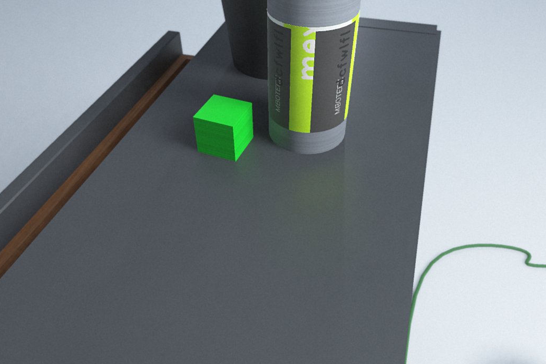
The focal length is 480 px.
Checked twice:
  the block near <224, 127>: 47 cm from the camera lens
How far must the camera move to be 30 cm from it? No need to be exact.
That would be 17 cm.
